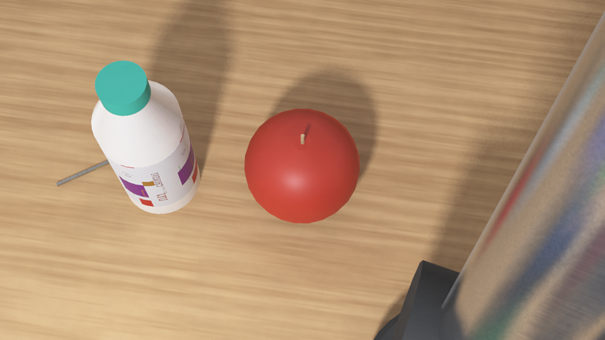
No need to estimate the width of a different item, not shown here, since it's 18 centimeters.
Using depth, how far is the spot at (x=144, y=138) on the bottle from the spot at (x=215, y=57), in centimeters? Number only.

17.1

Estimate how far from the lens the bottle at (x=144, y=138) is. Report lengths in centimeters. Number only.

43.8

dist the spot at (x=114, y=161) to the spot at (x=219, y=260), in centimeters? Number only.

11.2

